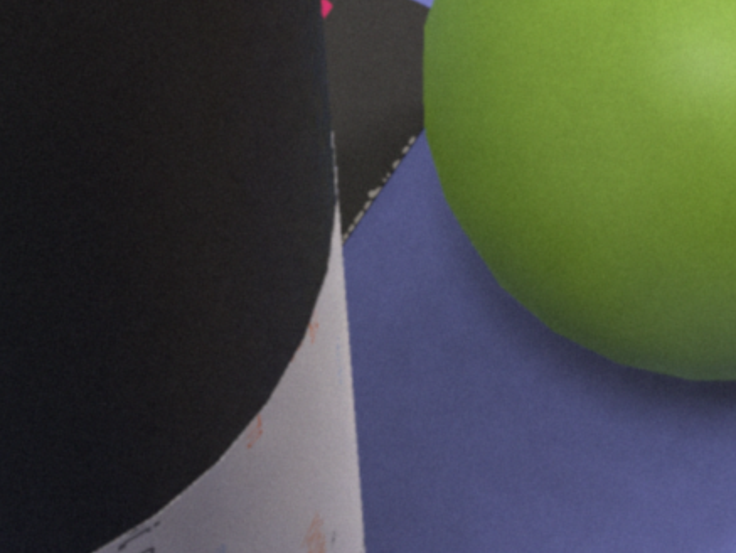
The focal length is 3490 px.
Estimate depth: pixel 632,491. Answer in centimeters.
~49.3 cm
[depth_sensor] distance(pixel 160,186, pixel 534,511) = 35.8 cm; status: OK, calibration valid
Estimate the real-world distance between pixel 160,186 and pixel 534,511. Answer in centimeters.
35.8 cm
